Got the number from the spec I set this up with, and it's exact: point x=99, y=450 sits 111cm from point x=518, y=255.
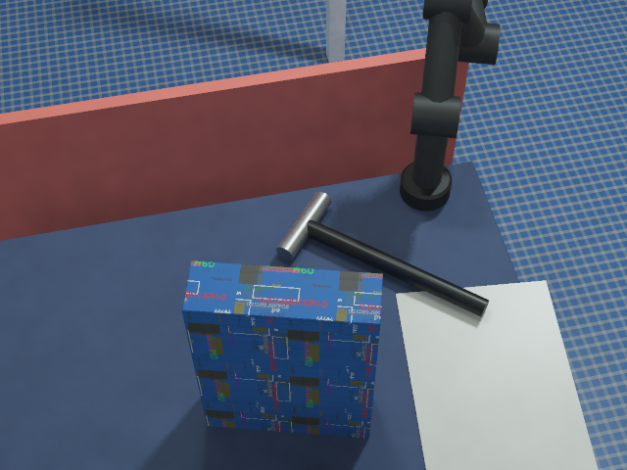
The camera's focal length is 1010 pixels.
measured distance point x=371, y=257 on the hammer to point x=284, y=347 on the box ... 24.5cm
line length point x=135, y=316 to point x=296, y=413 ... 20.8cm
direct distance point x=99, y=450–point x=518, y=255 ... 111cm
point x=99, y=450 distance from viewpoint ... 92cm
